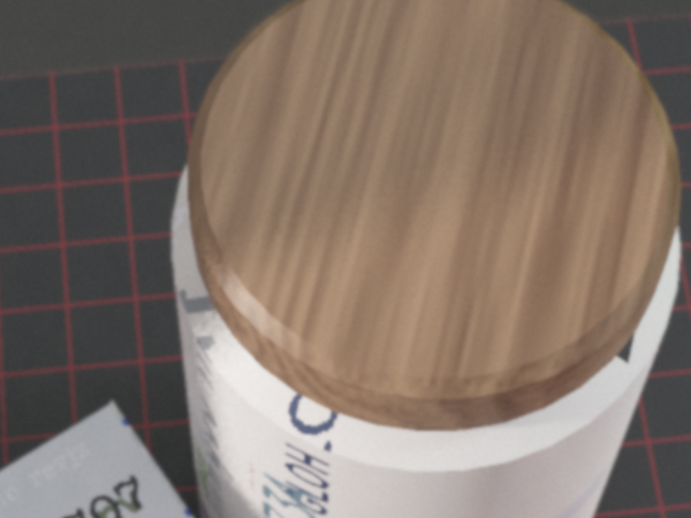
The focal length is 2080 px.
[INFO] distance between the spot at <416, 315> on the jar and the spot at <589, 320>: 0.022 m
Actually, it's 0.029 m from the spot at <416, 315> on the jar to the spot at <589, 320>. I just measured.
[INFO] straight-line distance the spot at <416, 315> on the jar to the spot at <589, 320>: 0.029 m
